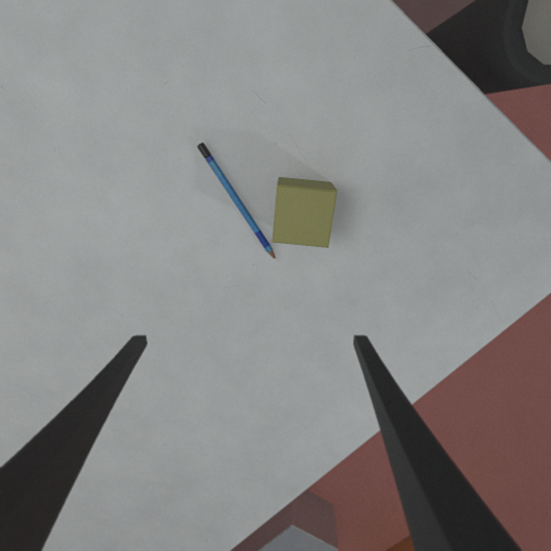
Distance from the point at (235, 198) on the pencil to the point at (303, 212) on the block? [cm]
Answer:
Straight line: 7.7 cm.
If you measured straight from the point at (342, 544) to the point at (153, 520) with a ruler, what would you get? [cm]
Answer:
Estimated: 205.4 cm.
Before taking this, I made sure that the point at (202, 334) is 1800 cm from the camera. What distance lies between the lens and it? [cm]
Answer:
I think there's been a mix-up: it looks like 40.2 cm, not 1800 cm.
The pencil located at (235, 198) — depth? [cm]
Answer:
It's about 33 cm away.
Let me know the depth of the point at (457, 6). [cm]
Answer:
Roughly 78.7 cm from the viewpoint.
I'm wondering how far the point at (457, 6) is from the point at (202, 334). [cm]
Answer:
Around 92.8 cm.
